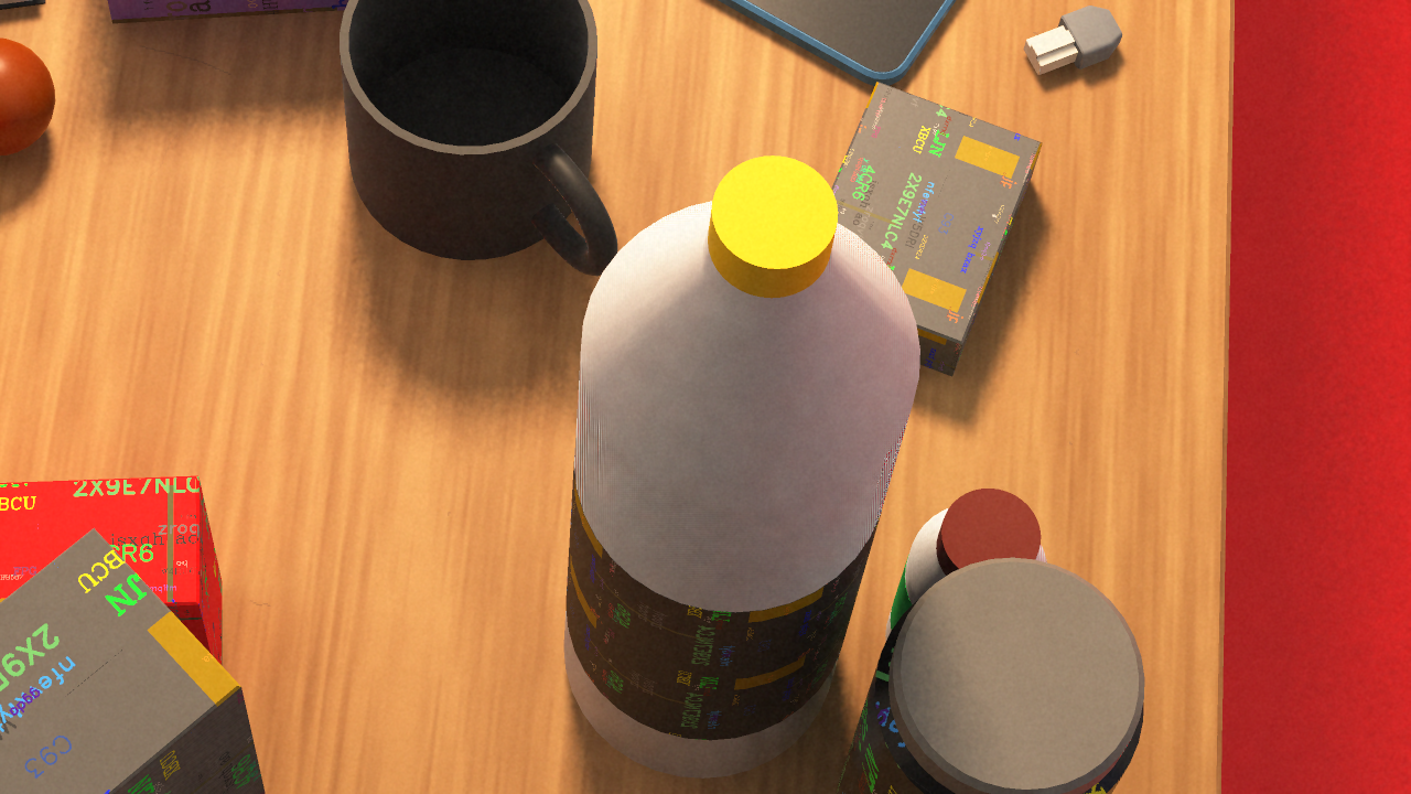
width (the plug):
0.8 inches
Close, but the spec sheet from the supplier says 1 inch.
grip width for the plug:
1 inch
